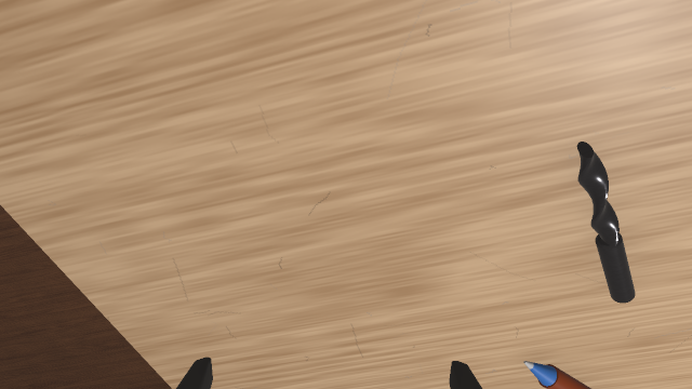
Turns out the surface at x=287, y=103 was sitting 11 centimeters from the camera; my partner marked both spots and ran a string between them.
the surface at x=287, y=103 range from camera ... 11 centimeters
